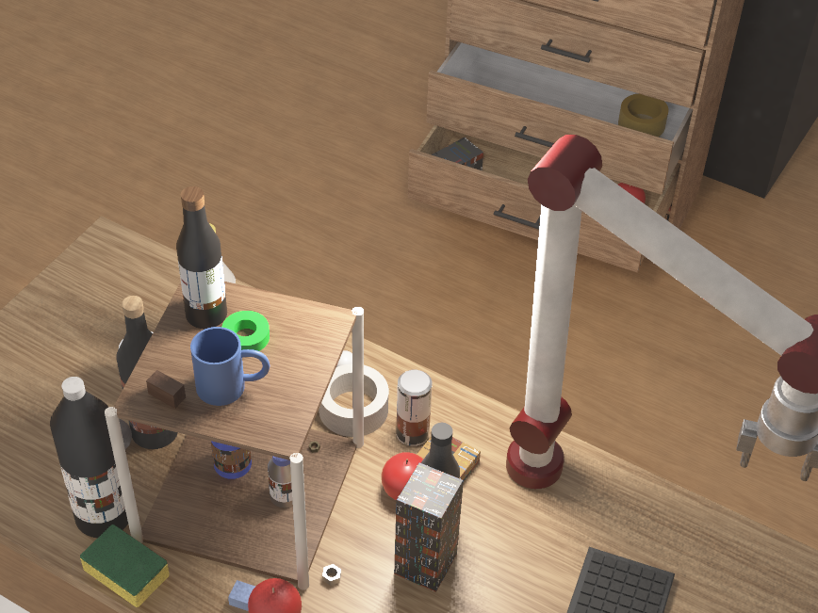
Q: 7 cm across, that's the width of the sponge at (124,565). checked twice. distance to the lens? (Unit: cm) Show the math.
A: Real span: about 7.0 cm (given)
Edge pixels: (109, 587), (140, 543)
Span in the image = sqrt((140 - 109)^2 + (587 - 543)^2) = 54 px
Focal length: about 1450 px
Depth = focal length * real span / span in the image = 1450 * 7.0 / 54 = 188.0 cm
